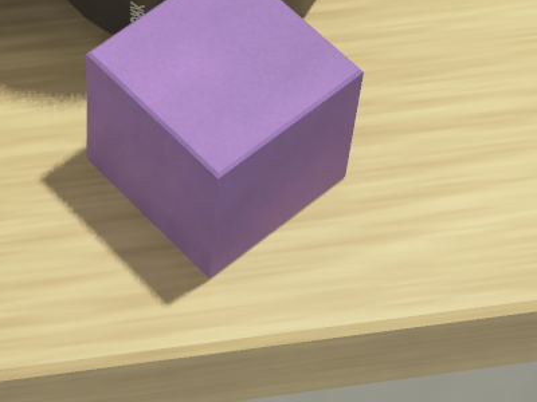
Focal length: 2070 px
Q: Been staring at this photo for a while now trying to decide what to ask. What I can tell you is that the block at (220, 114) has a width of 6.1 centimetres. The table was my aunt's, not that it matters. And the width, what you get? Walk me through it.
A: Actual span = 6.1 cm (your figure)
So the width is 6.1 cm.
